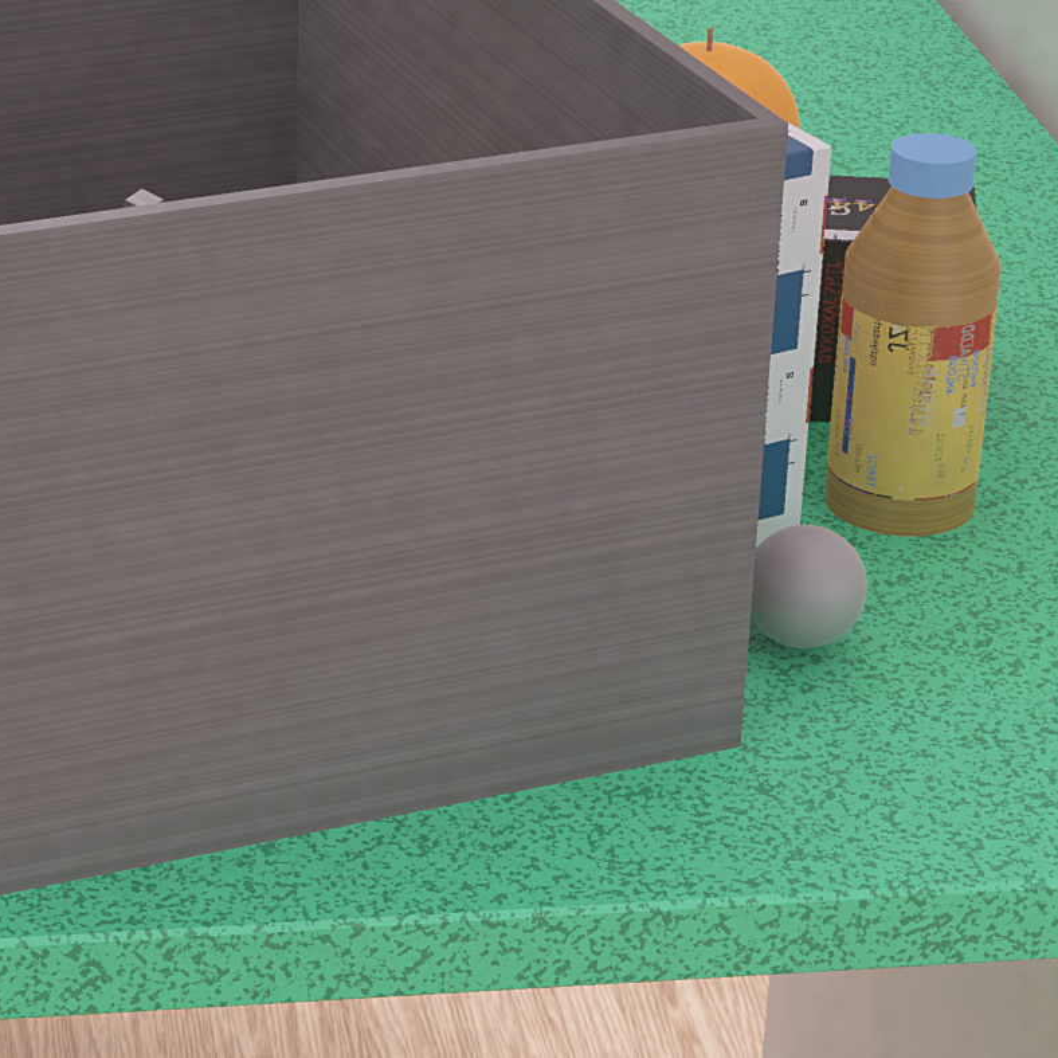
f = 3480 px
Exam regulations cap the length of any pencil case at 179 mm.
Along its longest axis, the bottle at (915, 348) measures 149 mm.
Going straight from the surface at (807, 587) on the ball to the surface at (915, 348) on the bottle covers 118 mm.
